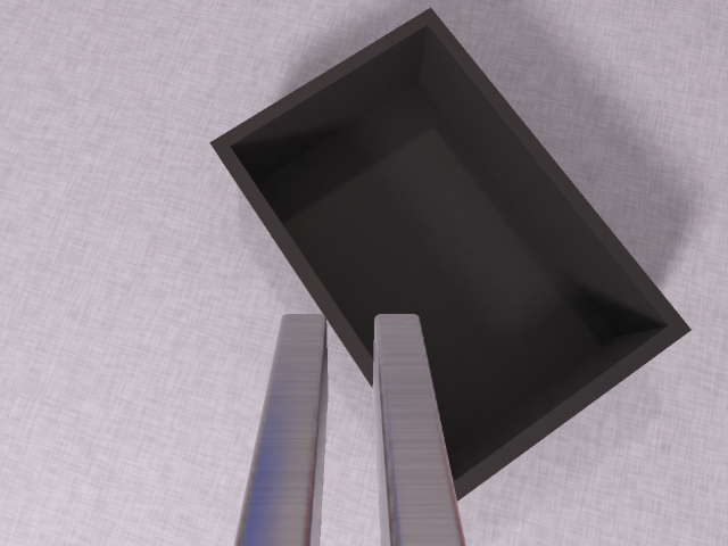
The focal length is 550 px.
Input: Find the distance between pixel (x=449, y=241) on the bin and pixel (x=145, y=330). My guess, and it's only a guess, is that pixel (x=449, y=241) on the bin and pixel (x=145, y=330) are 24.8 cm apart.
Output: about 19.3 cm
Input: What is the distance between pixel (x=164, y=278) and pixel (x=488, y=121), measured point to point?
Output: about 21.5 cm
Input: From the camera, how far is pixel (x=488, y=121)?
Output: about 30.7 cm
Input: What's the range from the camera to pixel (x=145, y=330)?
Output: about 33.2 cm
